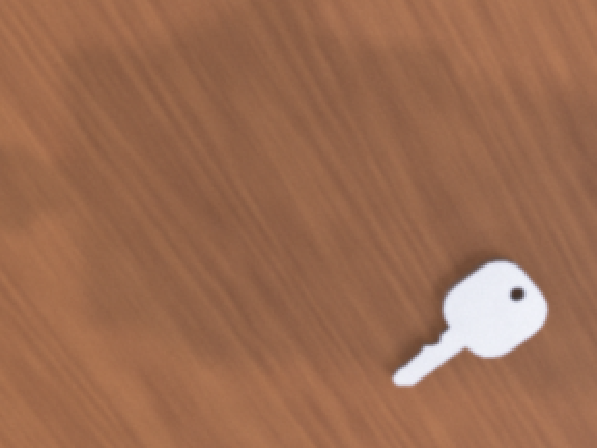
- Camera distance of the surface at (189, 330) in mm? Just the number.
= 260
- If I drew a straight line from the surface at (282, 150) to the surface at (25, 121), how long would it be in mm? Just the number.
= 59
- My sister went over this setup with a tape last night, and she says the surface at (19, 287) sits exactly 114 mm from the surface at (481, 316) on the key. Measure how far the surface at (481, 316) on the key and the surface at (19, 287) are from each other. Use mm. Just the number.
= 114
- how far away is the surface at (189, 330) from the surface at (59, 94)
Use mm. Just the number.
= 66
